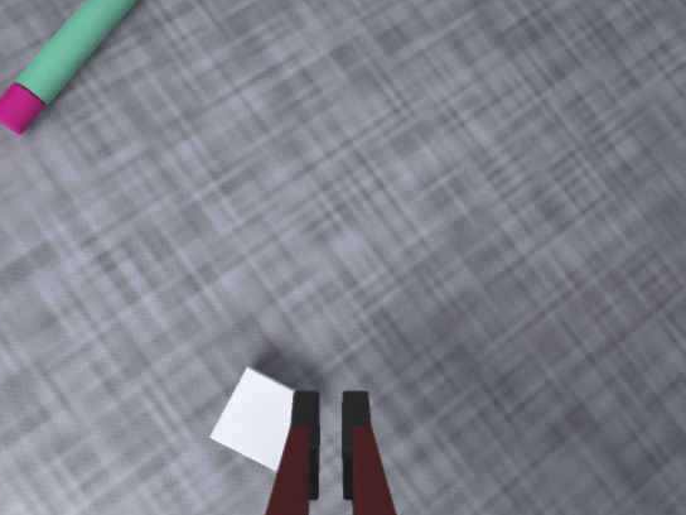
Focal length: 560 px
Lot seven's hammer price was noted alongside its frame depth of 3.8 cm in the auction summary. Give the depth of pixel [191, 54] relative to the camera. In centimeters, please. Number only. 21.9
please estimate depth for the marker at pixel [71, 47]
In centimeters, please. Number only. 20.2
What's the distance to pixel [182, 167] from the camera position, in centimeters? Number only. 21.1
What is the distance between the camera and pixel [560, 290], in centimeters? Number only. 22.1
